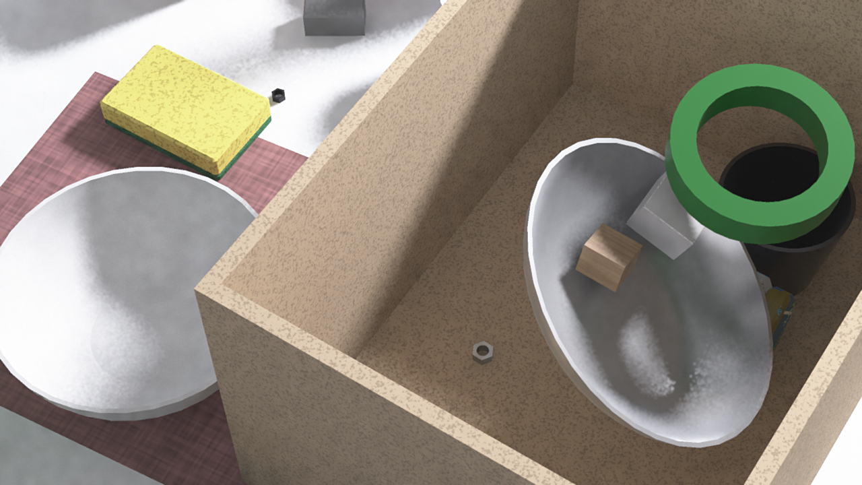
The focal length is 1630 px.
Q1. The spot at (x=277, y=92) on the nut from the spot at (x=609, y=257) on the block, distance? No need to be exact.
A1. 0.36 m.

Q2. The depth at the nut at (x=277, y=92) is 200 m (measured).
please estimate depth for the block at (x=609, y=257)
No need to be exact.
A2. 0.94 m.

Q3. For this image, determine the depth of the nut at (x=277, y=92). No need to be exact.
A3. About 1.2 m, going by the photo. Is 200 m a typo?

